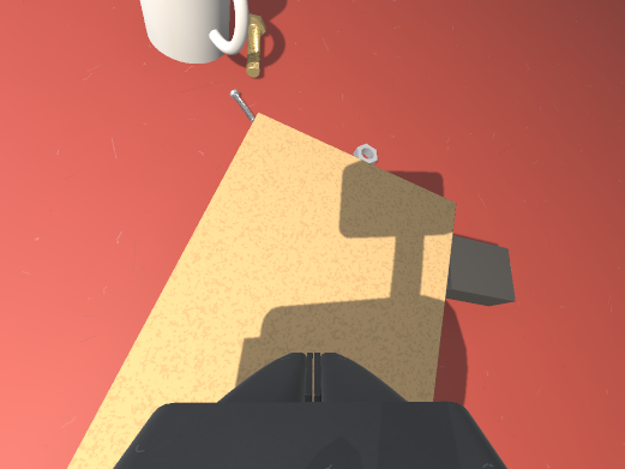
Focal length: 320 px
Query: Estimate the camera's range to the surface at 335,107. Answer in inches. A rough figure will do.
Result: 12
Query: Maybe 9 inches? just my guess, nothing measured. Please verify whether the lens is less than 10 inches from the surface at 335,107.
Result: No
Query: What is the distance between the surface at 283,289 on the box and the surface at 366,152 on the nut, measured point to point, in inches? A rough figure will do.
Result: 7
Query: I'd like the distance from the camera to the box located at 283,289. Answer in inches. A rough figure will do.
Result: 6
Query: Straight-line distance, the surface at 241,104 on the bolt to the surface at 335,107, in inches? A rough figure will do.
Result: 4
